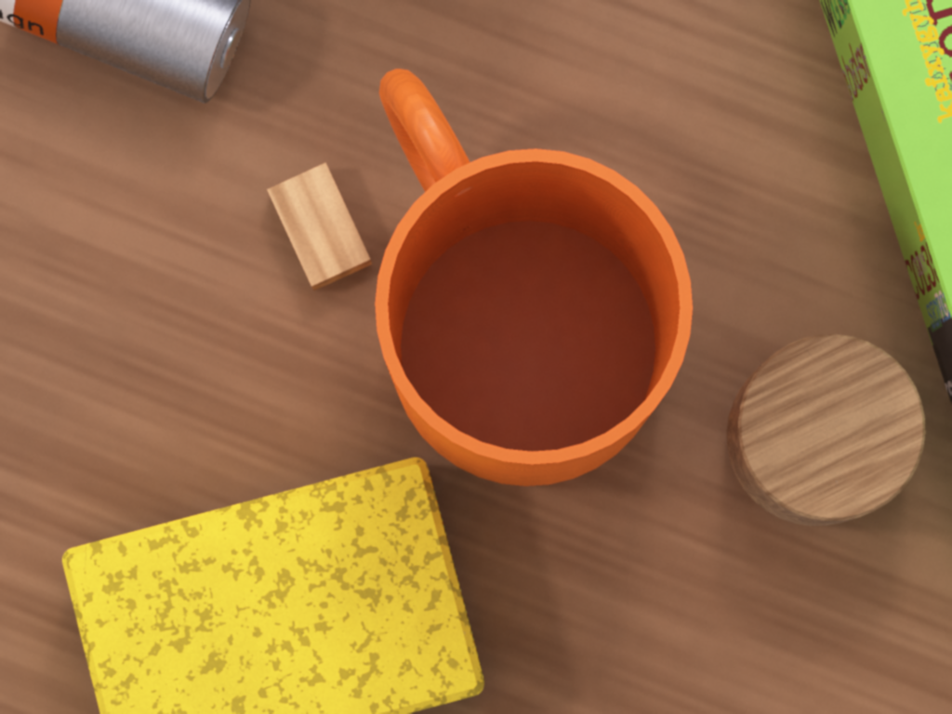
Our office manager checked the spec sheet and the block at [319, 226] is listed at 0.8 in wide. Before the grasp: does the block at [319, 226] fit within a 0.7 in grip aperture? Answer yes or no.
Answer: no
